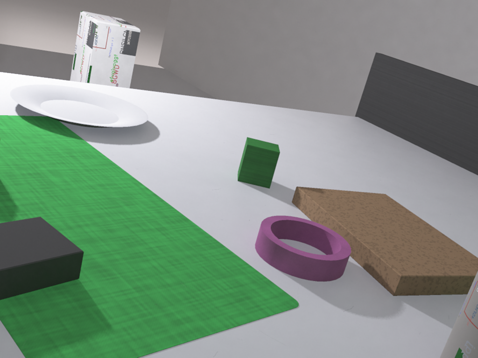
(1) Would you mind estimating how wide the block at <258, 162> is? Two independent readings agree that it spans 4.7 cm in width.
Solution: 4.7 cm
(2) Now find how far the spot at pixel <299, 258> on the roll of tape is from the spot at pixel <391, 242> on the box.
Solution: about 14.4 cm
